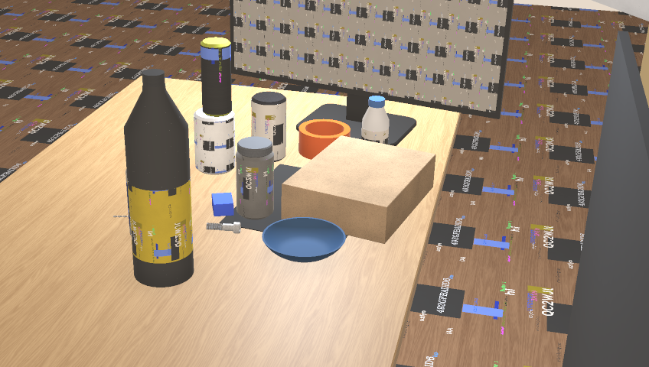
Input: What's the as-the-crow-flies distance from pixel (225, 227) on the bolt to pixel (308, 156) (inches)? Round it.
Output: 13 in
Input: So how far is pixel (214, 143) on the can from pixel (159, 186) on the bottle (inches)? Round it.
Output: 16 in
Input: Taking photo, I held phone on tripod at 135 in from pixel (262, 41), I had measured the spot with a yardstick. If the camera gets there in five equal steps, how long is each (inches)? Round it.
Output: 27 in
